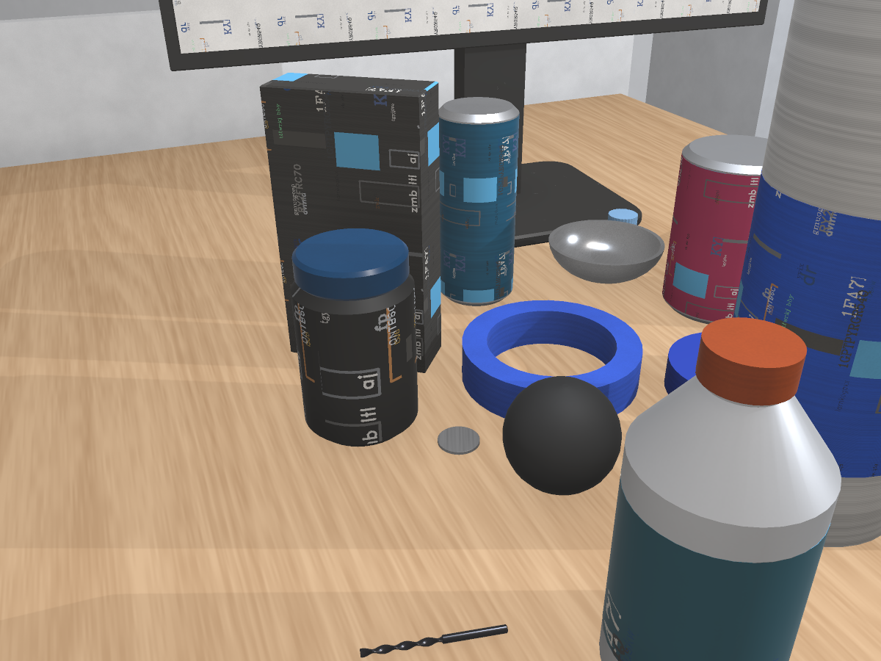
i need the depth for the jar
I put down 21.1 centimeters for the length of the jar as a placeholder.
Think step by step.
Real size ≈ 11.3 cm
Edges: (350, 228), (358, 445)
Apparent size = √((358 − 350)² + (445 − 228)²) = 217 px
Focal length ≈ 810 px
Depth = focal length × real size ÷ apparent size = 810 × 11.3 ÷ 217 = 42.2 cm
